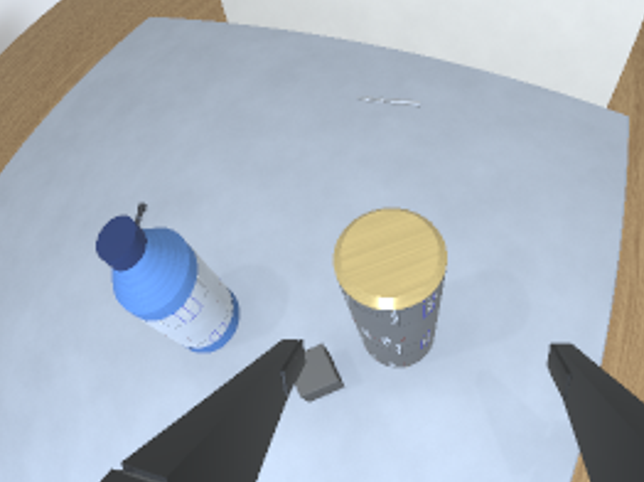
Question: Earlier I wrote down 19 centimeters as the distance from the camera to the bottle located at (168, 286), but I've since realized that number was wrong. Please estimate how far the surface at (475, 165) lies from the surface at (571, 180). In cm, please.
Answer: Approx. 9.4cm.

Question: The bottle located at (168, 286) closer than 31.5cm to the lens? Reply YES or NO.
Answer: YES.

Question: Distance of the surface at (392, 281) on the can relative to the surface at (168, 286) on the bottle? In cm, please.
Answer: Approx. 14.1cm.

